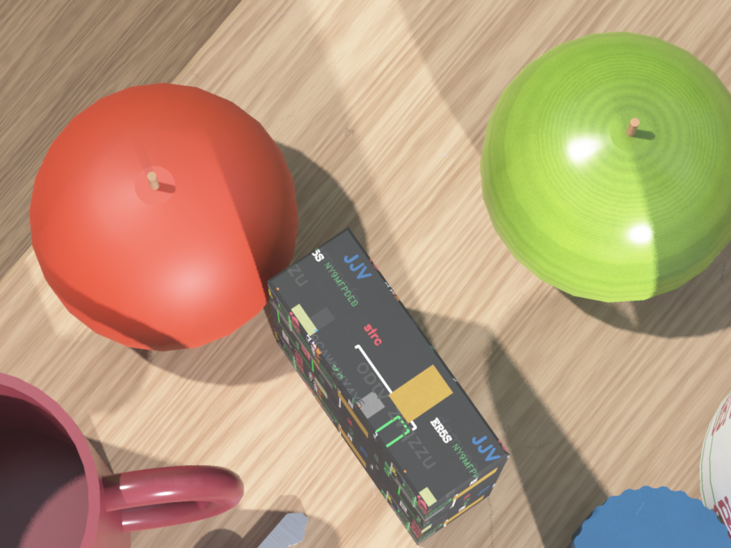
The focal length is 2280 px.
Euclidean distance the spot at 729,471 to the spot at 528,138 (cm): 10.9
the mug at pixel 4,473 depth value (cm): 68.5
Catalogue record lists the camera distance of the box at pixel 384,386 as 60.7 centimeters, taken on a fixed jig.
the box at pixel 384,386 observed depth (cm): 60.7
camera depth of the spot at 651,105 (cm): 64.1
